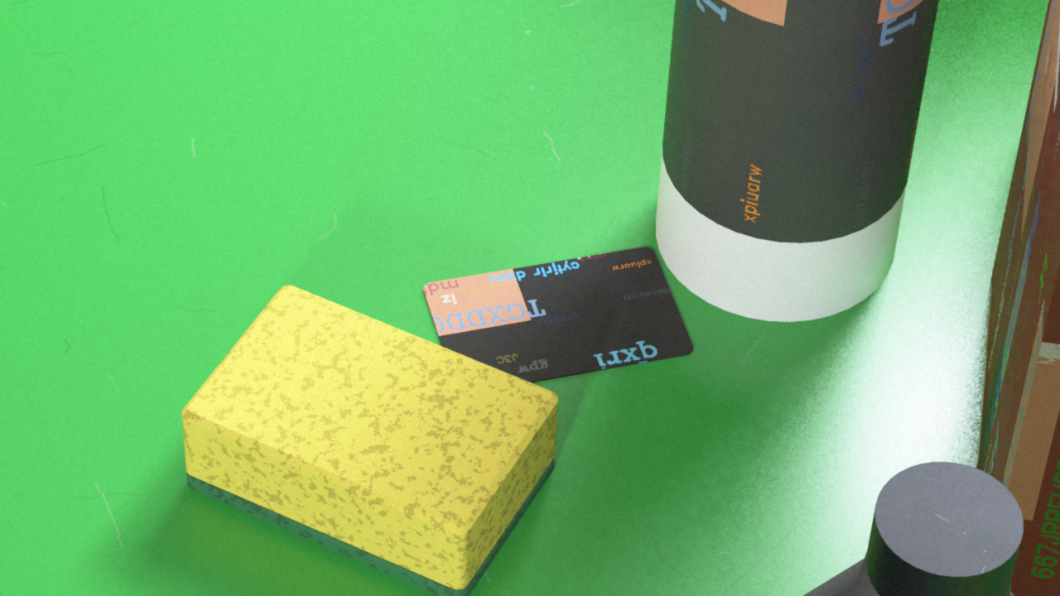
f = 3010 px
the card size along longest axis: 9 cm
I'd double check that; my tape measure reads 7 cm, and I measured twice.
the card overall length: 7 cm
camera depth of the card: 87 cm
